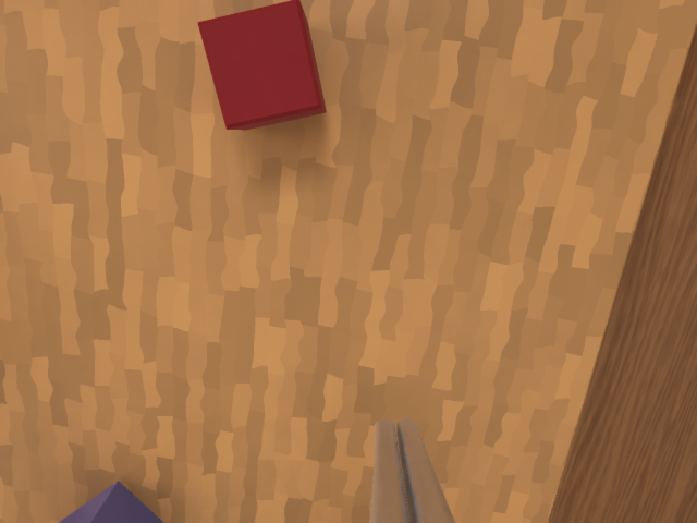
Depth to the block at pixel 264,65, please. Maybe 0.164 metres.
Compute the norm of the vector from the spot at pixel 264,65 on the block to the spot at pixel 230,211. It's about 0.076 metres.
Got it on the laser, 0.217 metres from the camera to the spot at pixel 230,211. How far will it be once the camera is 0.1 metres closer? That would be 0.117 metres.
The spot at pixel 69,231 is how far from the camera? 0.22 metres from the camera.
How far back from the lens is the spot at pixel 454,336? Depth: 0.235 metres.
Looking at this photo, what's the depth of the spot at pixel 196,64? The depth is 0.199 metres.
